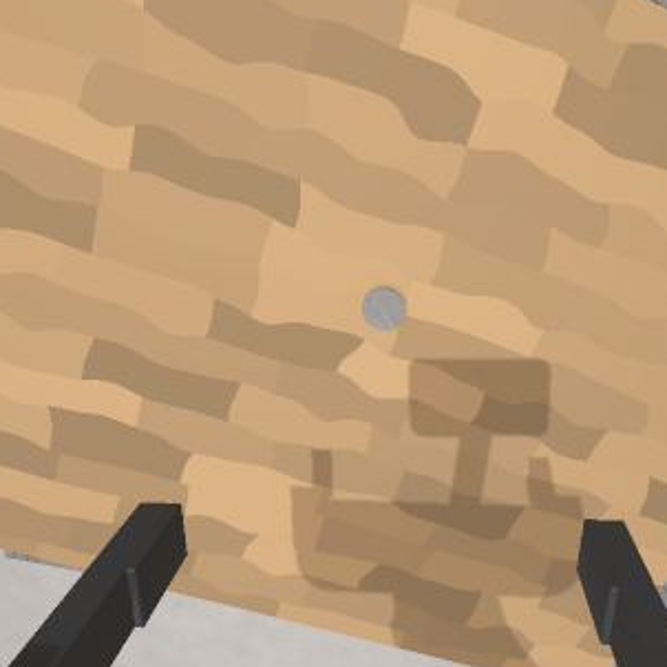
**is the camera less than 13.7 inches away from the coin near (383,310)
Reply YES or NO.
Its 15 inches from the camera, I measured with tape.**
NO

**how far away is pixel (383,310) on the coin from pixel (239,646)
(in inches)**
56.7 inches

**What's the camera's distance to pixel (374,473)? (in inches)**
16.5 inches

